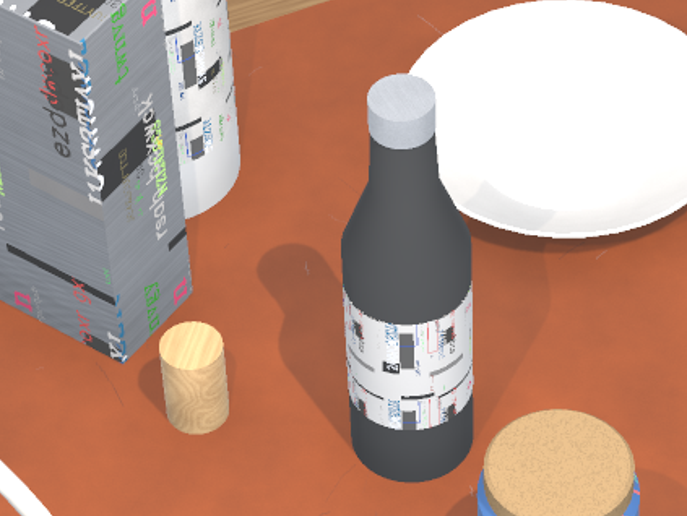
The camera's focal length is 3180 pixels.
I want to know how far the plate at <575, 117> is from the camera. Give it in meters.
1.7 m
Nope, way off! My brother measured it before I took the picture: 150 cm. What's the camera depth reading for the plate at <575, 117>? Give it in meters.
1.5 m
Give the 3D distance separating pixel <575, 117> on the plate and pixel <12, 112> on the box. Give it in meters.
0.3 m
